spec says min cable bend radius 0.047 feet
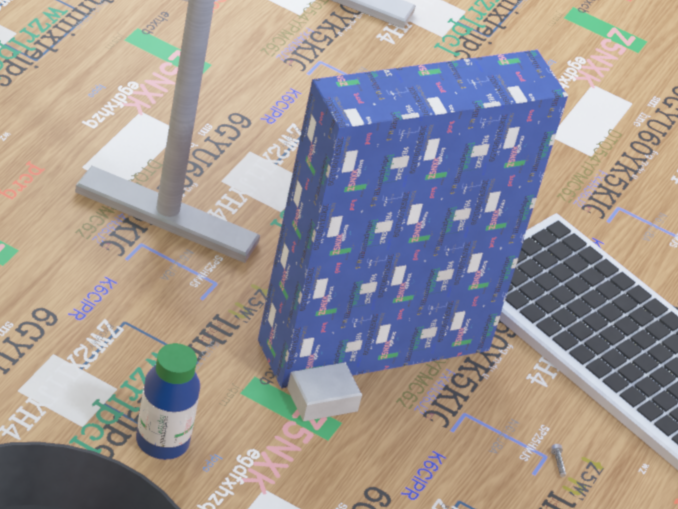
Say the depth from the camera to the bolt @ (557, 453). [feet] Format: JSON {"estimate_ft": 6.2}
